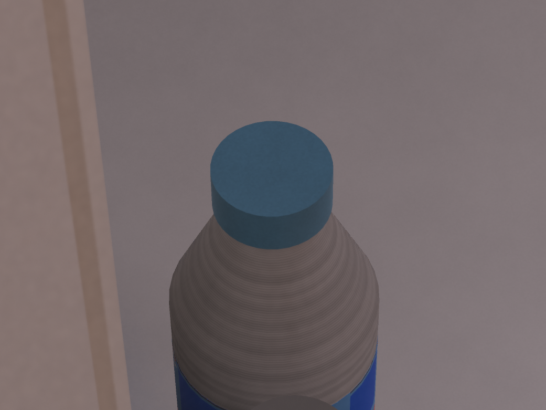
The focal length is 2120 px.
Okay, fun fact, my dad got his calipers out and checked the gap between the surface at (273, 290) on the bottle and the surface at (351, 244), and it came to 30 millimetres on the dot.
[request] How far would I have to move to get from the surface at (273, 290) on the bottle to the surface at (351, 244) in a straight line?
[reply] 30 millimetres
